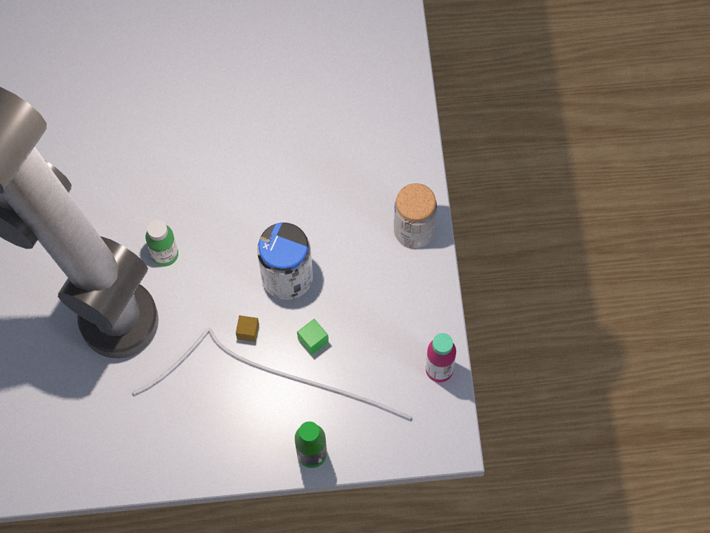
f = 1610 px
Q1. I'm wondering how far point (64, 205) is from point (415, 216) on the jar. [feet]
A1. 1.9

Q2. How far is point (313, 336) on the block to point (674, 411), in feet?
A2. 3.7

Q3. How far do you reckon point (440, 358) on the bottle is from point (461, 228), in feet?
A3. 3.6

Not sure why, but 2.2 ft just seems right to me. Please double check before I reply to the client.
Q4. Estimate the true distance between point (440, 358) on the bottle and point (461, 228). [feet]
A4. 3.6

